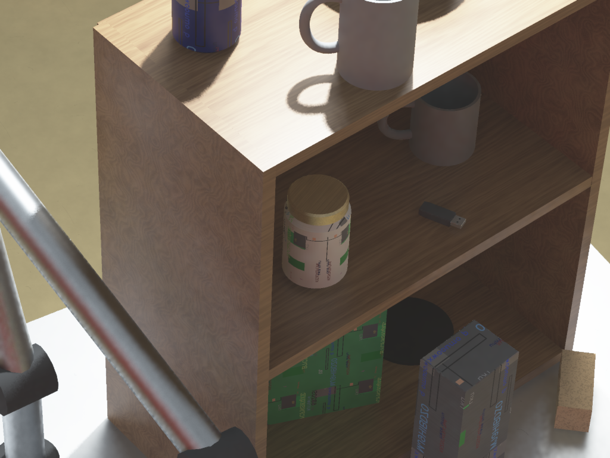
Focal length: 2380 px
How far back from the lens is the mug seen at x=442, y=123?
approximately 2.43 meters
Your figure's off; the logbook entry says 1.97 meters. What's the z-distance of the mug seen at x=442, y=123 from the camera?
1.97 meters
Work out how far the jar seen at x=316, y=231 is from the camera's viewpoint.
approximately 1.85 meters
